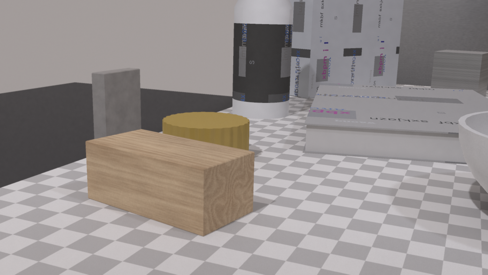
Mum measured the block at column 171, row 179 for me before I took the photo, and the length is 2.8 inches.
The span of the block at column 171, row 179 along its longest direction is 2.8 inches.
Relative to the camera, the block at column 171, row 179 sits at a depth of 7.5 inches.
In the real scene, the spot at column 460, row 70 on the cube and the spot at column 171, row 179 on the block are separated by 16.8 inches, point to point.
